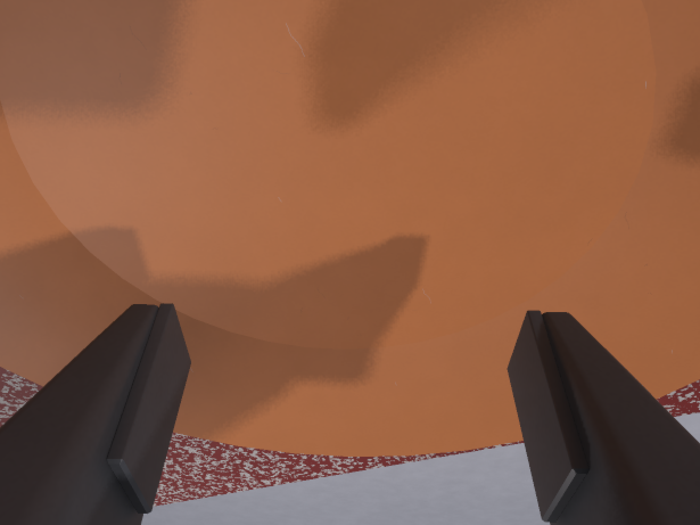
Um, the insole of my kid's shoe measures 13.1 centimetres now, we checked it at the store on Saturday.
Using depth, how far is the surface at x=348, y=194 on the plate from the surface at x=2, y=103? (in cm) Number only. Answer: 7.3
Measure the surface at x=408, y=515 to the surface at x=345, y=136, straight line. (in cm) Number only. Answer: 225.3
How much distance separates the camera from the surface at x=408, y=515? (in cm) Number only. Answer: 213
